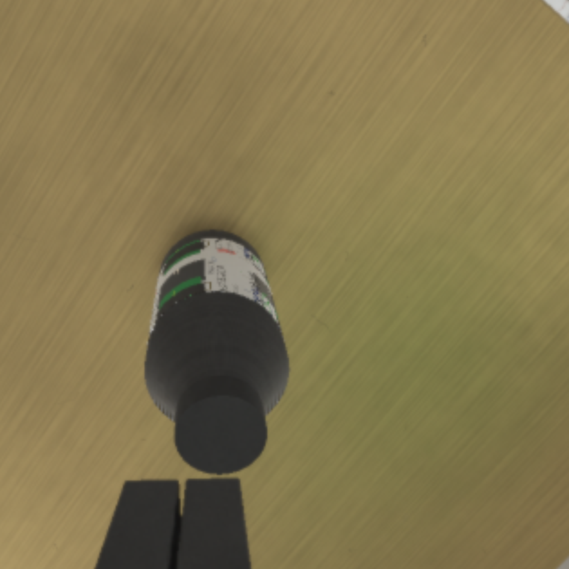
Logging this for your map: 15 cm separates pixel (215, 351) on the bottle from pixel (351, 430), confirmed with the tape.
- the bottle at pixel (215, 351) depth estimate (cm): 18.9
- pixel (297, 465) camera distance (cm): 32.3
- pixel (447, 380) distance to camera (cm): 31.6
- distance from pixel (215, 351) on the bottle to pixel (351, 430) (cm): 15
